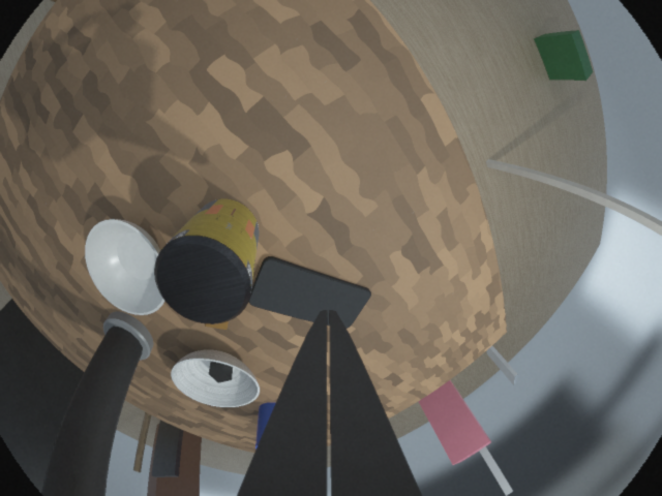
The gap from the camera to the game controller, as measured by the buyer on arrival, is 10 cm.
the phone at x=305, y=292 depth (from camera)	29 cm
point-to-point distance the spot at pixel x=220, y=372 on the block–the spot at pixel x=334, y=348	29 cm
